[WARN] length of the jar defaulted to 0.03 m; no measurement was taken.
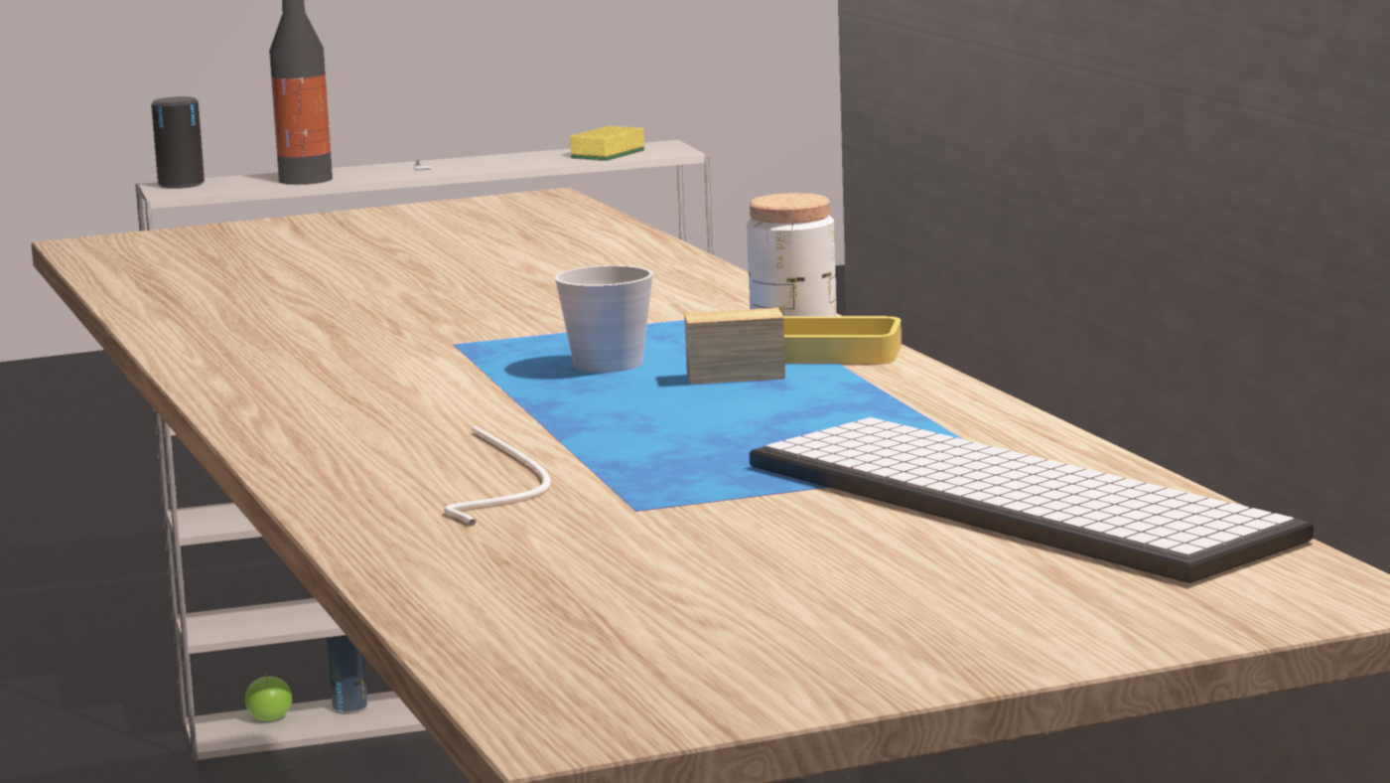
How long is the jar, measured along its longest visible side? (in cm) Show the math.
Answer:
Depth ≈ 263.7 cm
Endpoints: (789, 193), (792, 316)
Apparent size = sqrt((792 - 789)^2 + (316 - 193)^2) = 123 px
Focal length ≈ 2910 px
True size = depth * apparent size / focal length = 263.7 * 123 / 2910 = 11.1 cm
